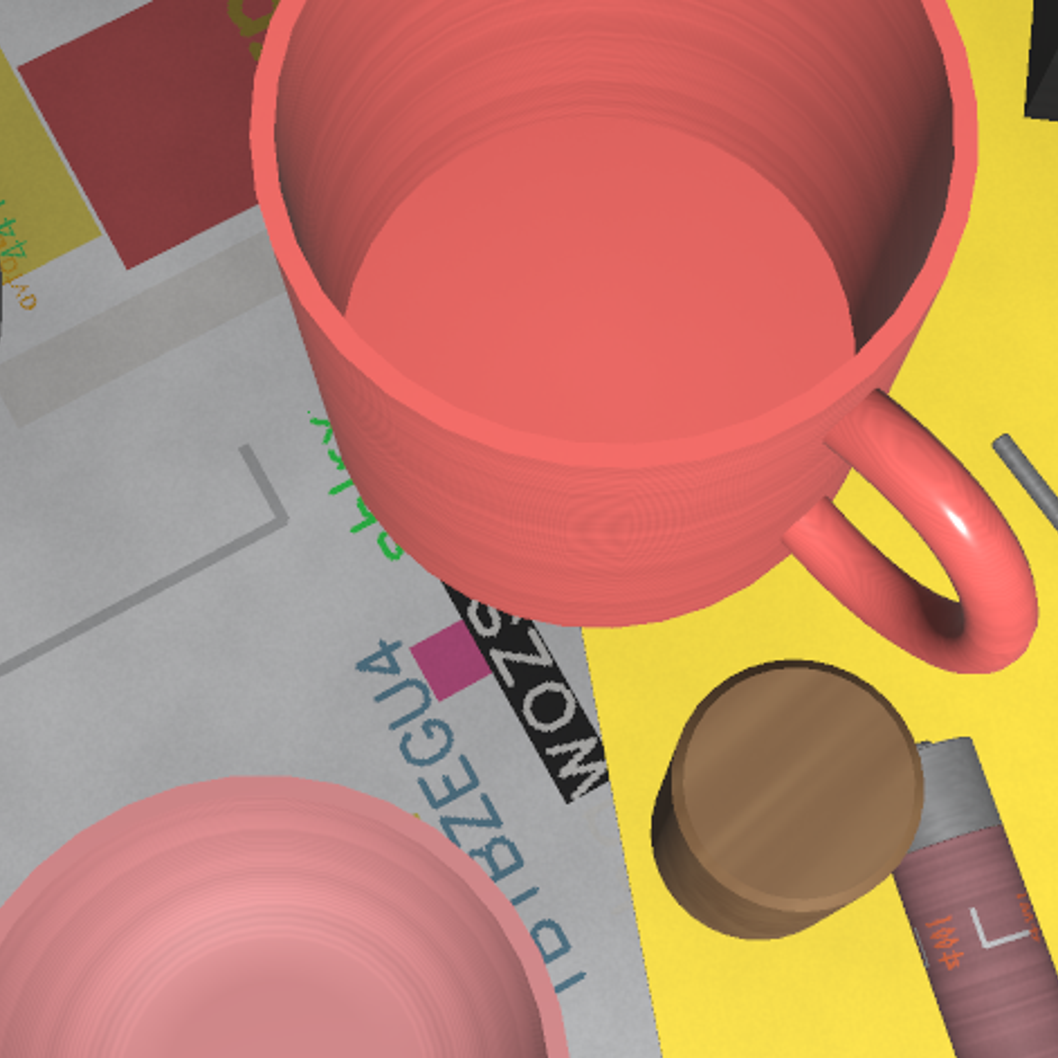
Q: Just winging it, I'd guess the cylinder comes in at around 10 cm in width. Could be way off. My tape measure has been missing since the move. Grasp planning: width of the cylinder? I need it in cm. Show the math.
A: Depth ~ 26.3 cm
Endpoints: (694, 713), (870, 889)
Size in pixels = sqrt((870 - 694)**2 + (889 - 713)**2) = 249 px
Focal length ~ 2030 px
Physical size = depth * size in pixels / focal length = 26.3 * 249 / 2030 = 3.2 cm
